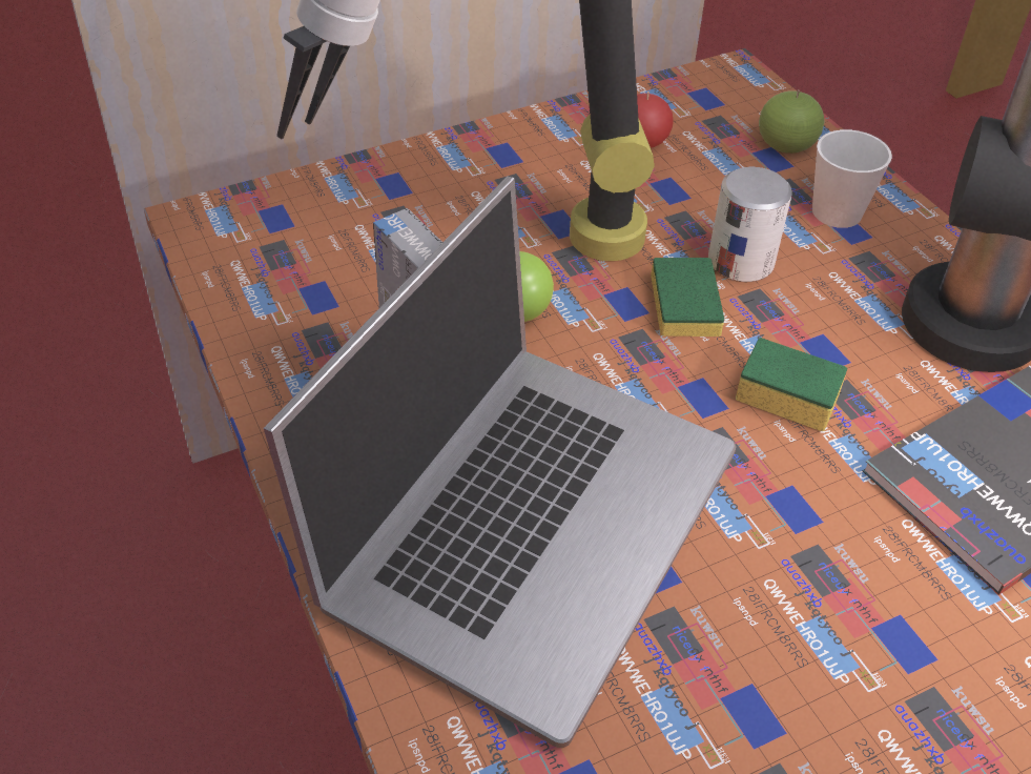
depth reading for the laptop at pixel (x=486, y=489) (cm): 106.2
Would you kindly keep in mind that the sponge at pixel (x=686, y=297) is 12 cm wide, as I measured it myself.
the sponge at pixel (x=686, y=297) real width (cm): 12
